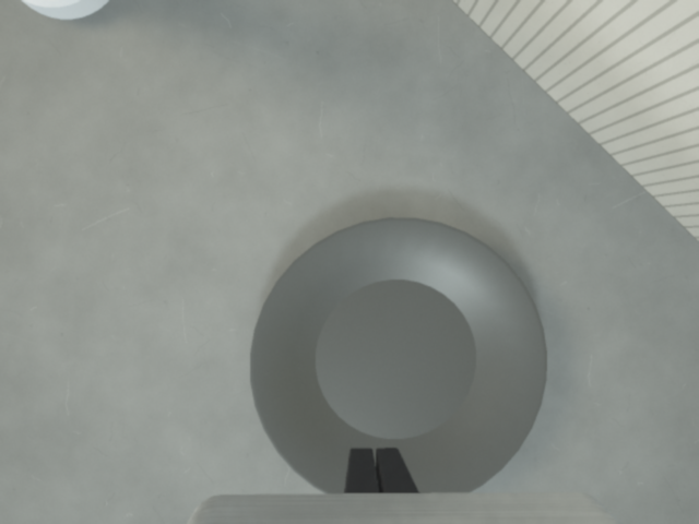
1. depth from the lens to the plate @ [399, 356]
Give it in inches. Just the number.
13.9
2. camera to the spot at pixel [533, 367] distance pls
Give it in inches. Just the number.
13.4
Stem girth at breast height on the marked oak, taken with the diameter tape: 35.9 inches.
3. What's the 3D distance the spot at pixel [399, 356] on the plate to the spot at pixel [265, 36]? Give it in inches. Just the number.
10.8
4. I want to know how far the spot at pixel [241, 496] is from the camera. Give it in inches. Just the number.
2.9
